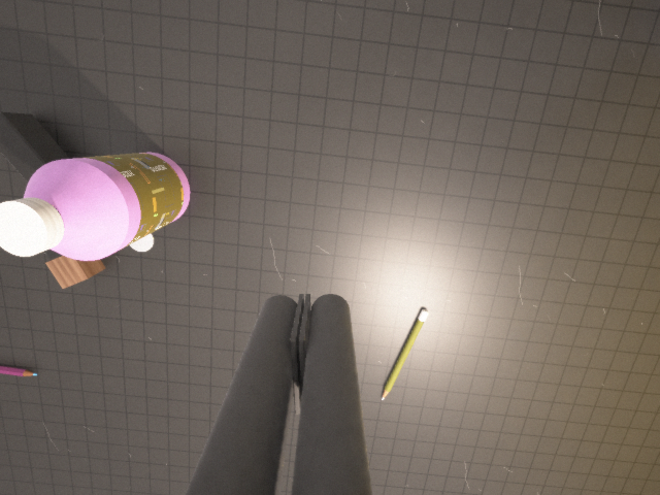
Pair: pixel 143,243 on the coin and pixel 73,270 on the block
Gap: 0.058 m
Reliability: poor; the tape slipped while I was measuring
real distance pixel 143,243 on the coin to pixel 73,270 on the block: 0.063 m
